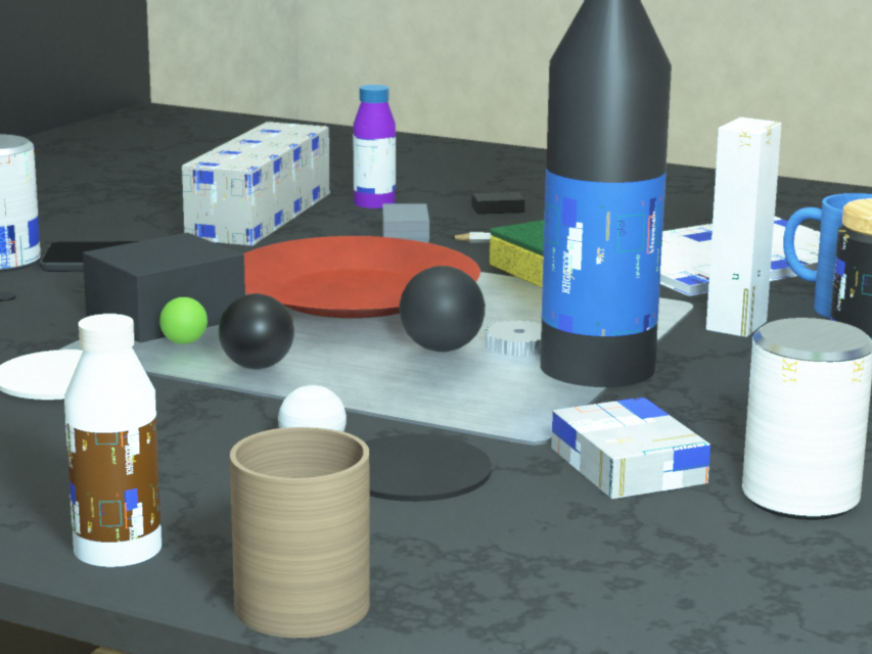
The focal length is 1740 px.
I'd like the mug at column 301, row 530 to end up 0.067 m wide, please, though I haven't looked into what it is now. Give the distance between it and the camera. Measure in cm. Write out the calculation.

Physical span ≈ 7.2 cm
Opposite edges: (233, 532), (368, 531)
Apparent span = sqrt((368 - 233)^2 + (532 - 531)^2) = 135 px
Distance = focal length * physical span / apparent span = 1740 * 7.2 / 135 = 92.8 cm
